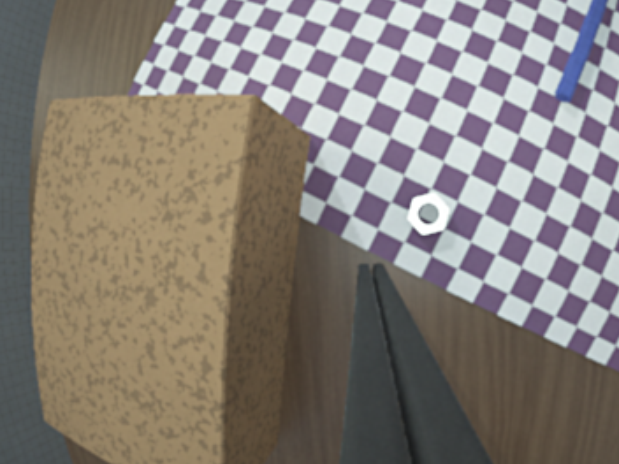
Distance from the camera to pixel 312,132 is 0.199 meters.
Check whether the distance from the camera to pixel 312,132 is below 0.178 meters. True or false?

false

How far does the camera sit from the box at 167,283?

about 0.14 meters

